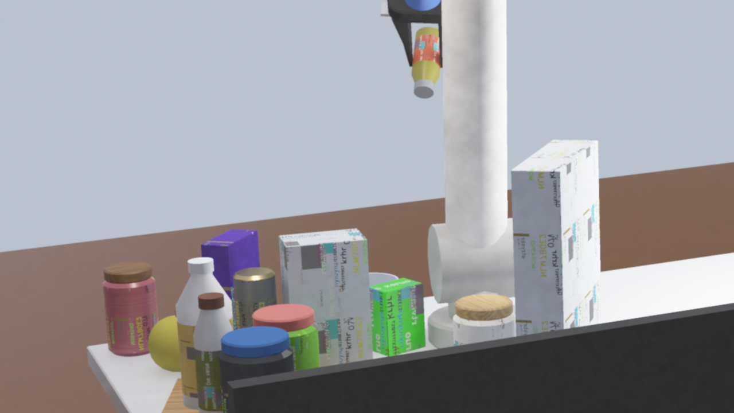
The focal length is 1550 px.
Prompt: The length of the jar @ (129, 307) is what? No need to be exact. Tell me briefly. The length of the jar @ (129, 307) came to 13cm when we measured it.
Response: 13cm end to end.

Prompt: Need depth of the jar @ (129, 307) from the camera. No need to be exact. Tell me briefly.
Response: 210cm.

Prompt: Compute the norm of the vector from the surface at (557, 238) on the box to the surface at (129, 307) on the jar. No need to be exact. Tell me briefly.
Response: 66cm

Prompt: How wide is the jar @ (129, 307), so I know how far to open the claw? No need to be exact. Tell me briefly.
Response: 7cm

